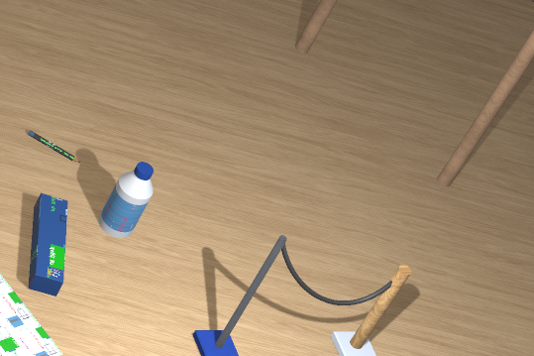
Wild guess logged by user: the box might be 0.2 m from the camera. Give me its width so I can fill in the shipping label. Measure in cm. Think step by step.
Depth ≈ 391.6 cm
Edge pixels: (32, 243), (64, 245)
Size in pixels = √((64 - 32)² + (245 - 243)²) = 32 px
Focal length ≈ 2420 px
Physical size = depth · size in pixels / focal length = 391.6 · 32 / 2420 = 5.2 cm
